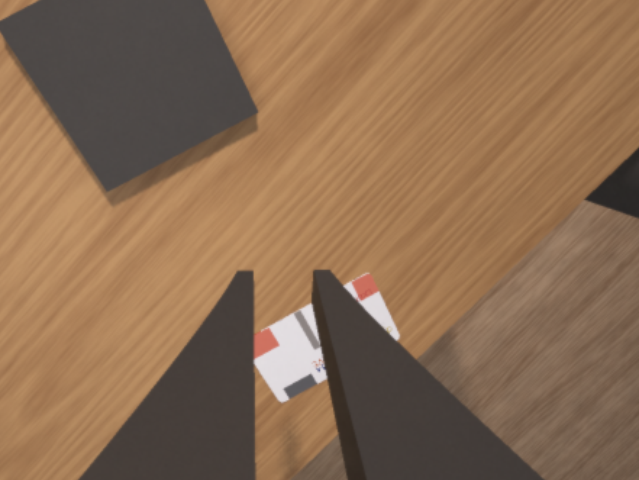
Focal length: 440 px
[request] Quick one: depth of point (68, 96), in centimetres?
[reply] Approximately 17.7 cm.
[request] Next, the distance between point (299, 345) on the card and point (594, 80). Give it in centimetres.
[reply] It comes to 22.3 cm.
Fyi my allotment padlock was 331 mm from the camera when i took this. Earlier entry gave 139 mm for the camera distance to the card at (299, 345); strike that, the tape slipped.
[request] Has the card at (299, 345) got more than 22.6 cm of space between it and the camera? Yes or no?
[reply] yes
